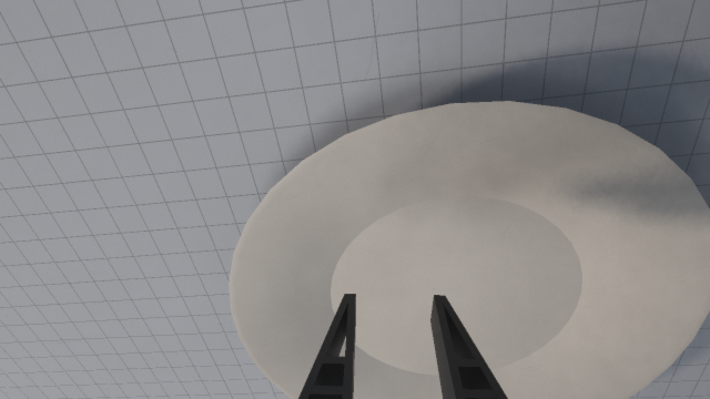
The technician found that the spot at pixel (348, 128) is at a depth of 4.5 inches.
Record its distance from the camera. 4.5 inches
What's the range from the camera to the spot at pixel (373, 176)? ~4.4 inches
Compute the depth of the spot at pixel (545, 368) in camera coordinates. ~6.2 inches
